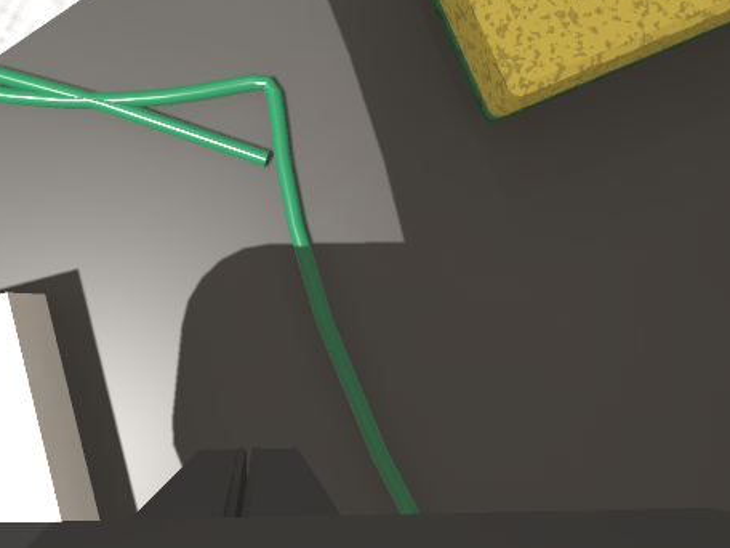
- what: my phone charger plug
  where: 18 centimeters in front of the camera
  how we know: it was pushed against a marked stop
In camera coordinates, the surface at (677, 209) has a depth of 20 centimeters.
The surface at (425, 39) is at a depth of 19 centimeters.
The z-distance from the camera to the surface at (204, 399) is 18 centimeters.
